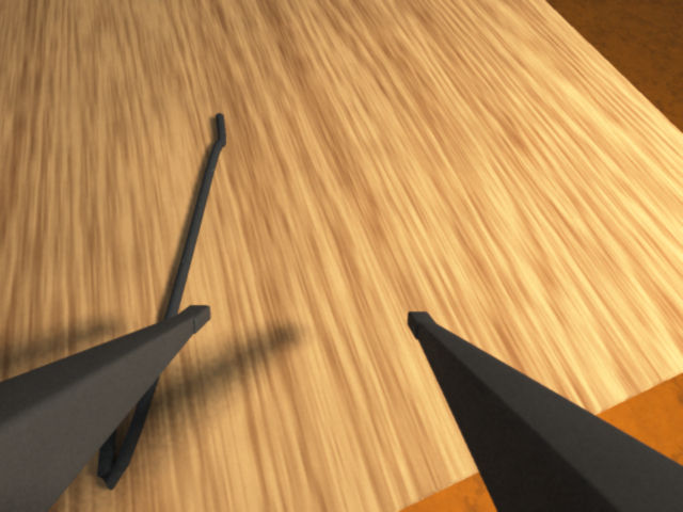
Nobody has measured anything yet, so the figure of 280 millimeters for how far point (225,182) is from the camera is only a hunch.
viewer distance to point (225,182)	242 millimeters
